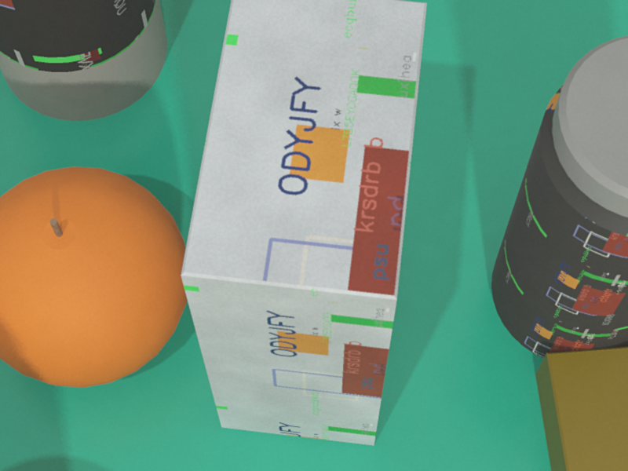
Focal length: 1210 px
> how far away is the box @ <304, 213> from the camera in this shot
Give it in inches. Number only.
13.5
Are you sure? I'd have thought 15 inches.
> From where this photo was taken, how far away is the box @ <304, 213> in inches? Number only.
13.5
